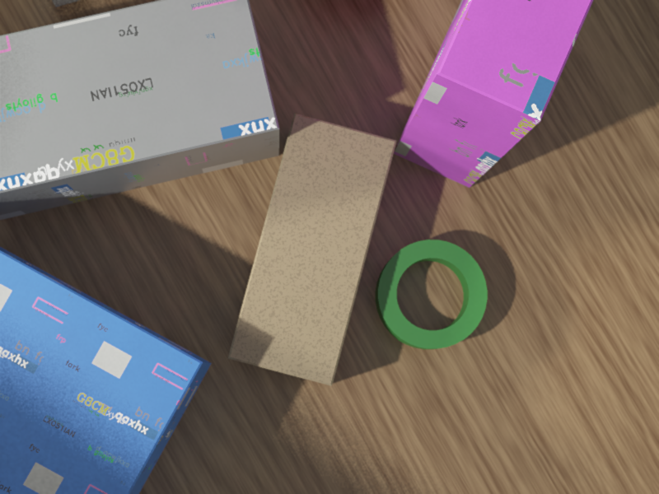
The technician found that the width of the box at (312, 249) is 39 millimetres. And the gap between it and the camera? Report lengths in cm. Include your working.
Physical size ≈ 3.9 cm (from the question)
Opposite edges: (261, 235), (363, 263)
Size in the image = √((363 - 261)² + (263 - 235)²) = 106 px
Focal length ≈ 1460 px
Depth = focal length · physical size / size in the image = 1460 · 3.9 / 106 = 53.7 cm
